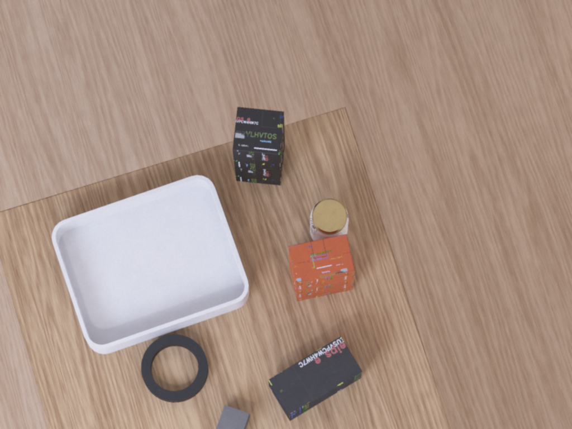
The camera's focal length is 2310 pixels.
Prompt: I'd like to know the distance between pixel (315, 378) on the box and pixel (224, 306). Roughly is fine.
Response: 0.2 m.

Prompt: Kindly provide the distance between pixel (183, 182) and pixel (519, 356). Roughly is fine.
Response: 1 m.

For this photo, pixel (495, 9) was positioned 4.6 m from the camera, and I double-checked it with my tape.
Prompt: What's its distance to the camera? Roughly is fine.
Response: 4.6 m.

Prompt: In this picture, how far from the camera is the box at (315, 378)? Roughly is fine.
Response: 3.6 m.

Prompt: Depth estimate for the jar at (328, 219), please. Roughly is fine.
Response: 3.6 m.

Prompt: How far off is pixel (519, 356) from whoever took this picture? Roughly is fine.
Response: 4.5 m.

